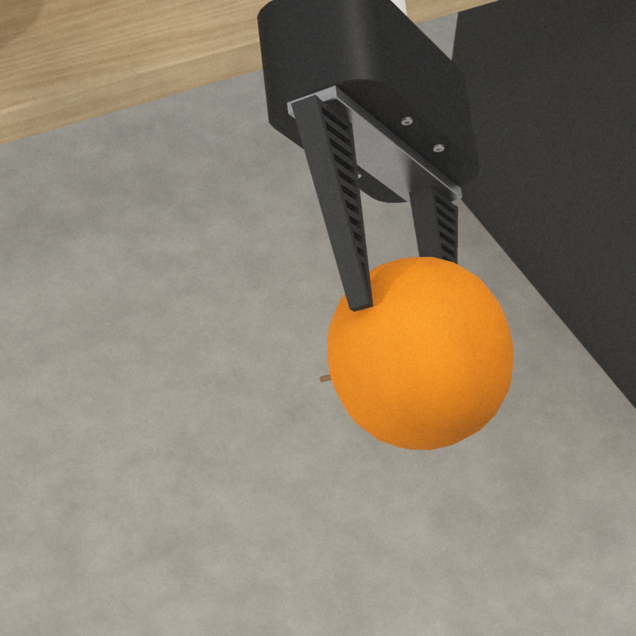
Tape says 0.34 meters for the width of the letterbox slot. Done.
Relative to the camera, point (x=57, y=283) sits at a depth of 2.031 meters.
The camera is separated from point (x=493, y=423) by 1.9 meters.
